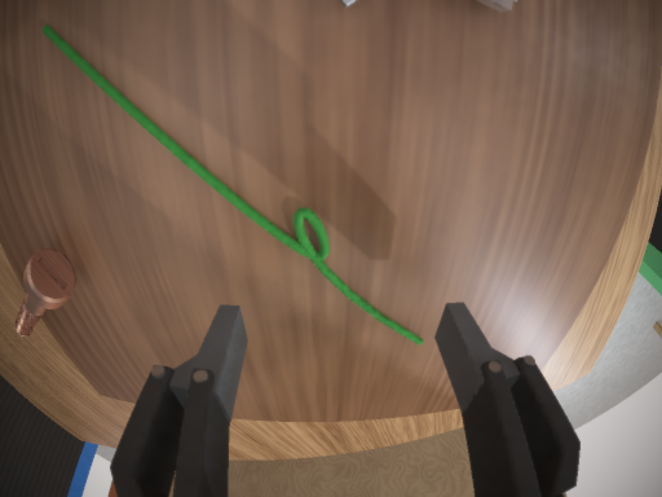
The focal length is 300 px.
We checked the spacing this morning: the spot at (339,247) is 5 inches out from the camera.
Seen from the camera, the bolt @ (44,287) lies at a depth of 4 inches.
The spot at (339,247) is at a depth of 5 inches.
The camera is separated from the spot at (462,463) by 15 inches.
